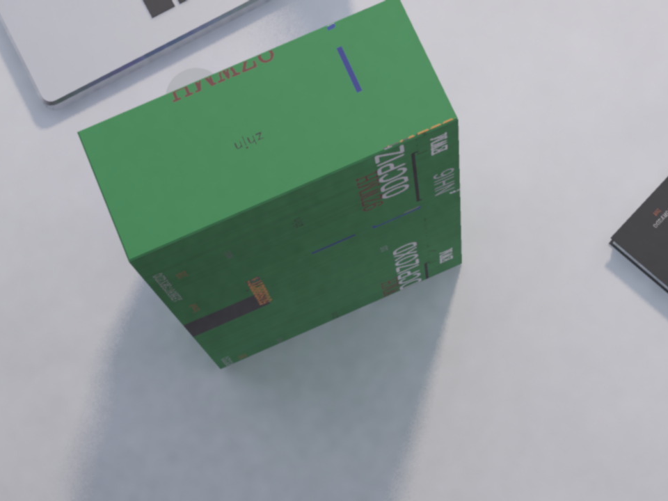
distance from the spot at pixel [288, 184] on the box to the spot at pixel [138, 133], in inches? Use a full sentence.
As the crow flies, the spot at pixel [288, 184] on the box to the spot at pixel [138, 133] is 2.8 in.

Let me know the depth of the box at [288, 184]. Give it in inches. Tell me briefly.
The box at [288, 184] sits 24.2 in from the camera.

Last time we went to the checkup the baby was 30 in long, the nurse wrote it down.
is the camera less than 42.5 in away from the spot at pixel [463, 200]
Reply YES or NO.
YES

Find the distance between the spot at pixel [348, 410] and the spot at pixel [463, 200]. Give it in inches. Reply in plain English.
Straight-line distance, the spot at pixel [348, 410] to the spot at pixel [463, 200]: 5.6 in.

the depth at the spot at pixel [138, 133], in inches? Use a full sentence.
The camera is separated from the spot at pixel [138, 133] by 24.7 in.

